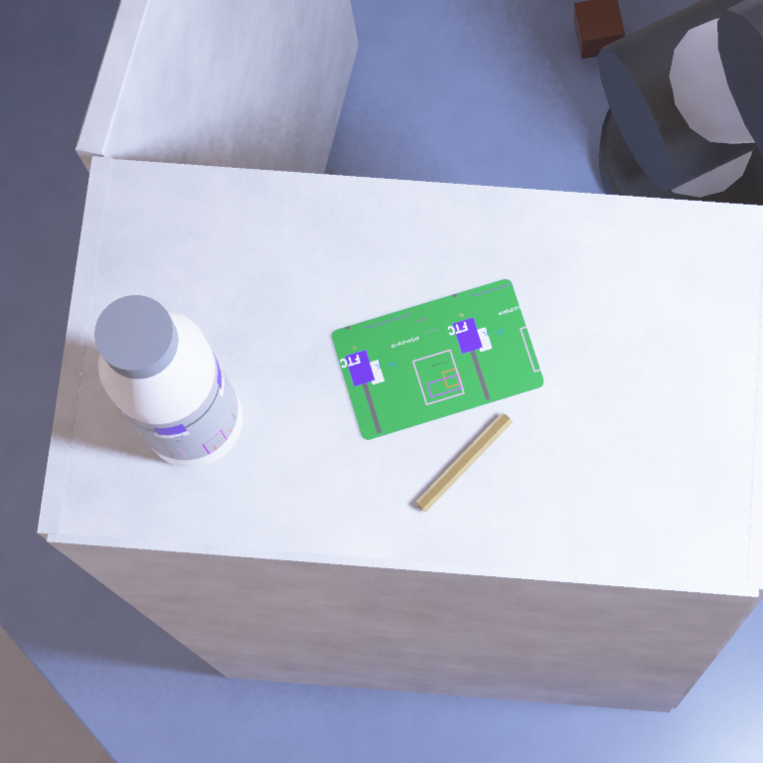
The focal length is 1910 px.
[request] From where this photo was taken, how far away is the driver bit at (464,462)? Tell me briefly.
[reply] It's about 84.7 cm away.
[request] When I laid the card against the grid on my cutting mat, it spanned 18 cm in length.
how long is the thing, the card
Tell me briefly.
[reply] 18 cm.
